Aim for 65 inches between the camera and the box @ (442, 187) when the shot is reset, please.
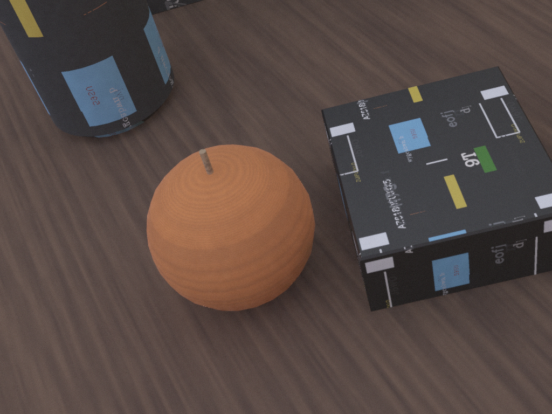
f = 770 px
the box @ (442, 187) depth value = 11 inches
